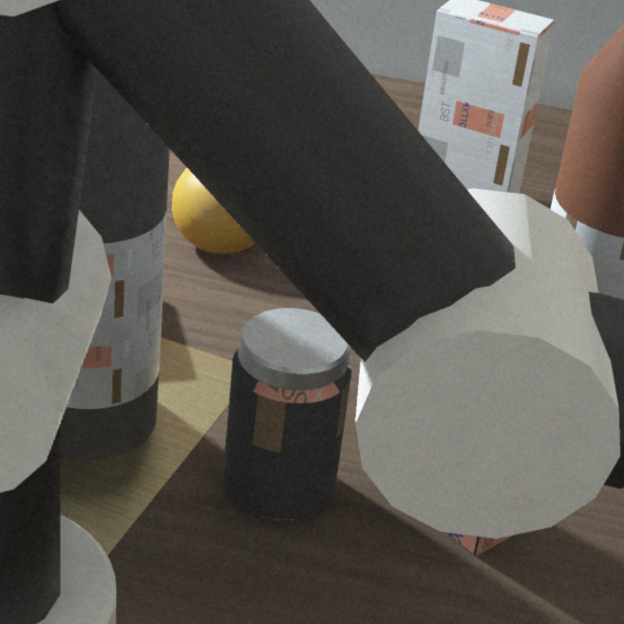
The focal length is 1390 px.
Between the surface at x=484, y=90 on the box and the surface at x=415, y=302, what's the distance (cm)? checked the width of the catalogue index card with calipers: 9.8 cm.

57.8 cm

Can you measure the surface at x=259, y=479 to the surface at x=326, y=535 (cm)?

5.4 cm

